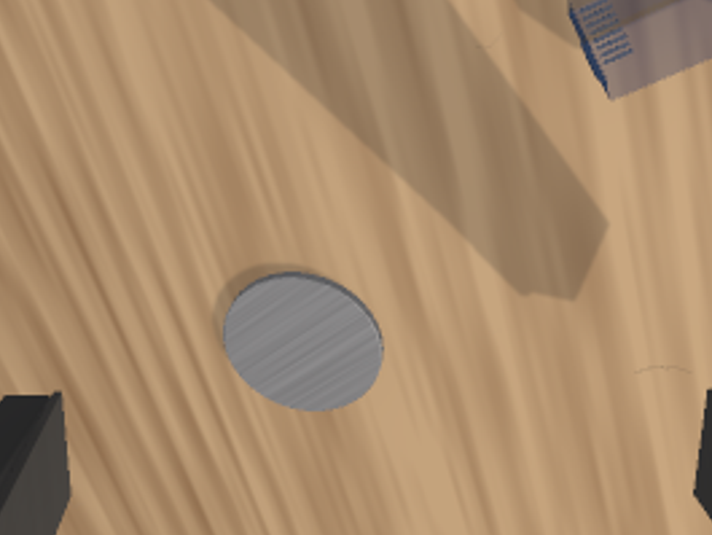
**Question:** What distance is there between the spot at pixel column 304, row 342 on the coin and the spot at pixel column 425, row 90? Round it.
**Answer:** 4 cm

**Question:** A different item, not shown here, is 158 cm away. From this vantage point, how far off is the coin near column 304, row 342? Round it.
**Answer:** 15 cm

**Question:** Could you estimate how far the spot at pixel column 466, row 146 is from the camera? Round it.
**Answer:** 13 cm

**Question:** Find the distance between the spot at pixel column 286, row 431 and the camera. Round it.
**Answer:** 16 cm

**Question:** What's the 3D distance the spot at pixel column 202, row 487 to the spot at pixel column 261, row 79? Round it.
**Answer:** 8 cm

